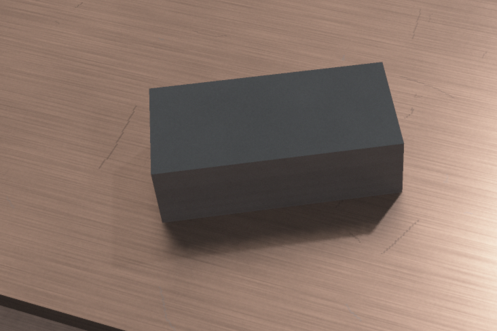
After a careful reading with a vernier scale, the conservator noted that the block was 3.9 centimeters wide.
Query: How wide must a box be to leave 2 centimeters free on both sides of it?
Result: 7.9 centimeters
